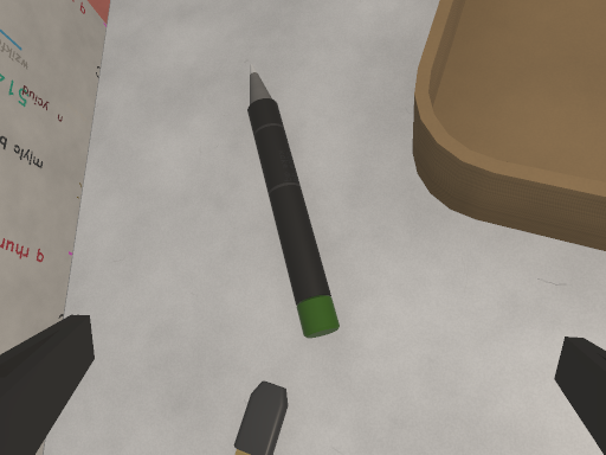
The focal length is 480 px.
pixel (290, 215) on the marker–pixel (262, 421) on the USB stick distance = 8.2 cm
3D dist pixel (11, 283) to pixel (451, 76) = 47.9 cm
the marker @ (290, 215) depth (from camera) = 20.1 cm
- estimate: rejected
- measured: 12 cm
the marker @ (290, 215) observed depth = 12 cm
